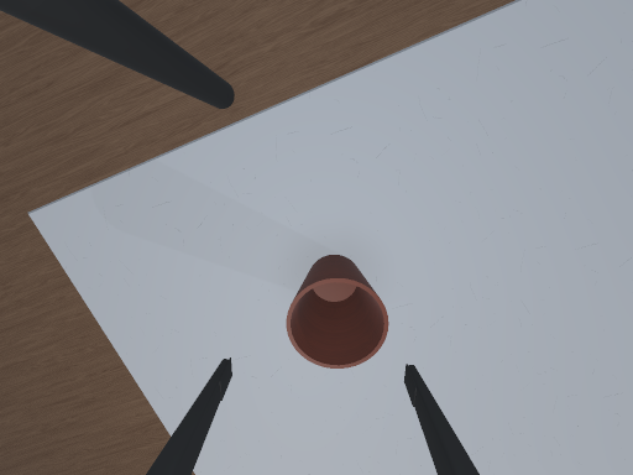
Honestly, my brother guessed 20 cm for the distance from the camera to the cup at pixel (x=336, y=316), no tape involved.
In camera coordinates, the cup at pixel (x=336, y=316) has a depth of 26 cm.
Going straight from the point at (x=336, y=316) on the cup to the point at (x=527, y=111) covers 23 cm.
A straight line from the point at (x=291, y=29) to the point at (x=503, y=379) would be 107 cm long.
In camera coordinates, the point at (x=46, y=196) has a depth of 111 cm.
